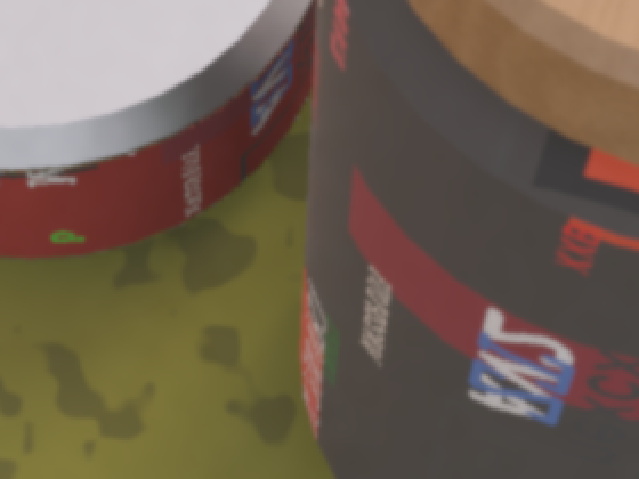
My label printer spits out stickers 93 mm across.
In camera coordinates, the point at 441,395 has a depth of 220 mm.
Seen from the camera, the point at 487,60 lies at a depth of 168 mm.
